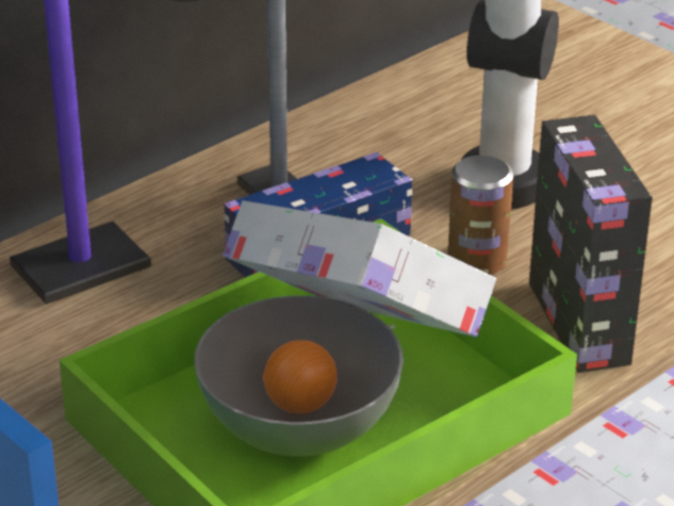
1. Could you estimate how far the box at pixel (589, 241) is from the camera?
~174 centimetres.
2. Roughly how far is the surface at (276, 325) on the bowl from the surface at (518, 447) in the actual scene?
~27 centimetres.
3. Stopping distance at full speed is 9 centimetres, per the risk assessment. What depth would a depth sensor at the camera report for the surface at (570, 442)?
~309 centimetres.
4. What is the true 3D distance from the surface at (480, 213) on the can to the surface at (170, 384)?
~38 centimetres.
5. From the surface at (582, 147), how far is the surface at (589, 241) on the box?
~11 centimetres.
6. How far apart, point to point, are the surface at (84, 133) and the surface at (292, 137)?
~27 centimetres.
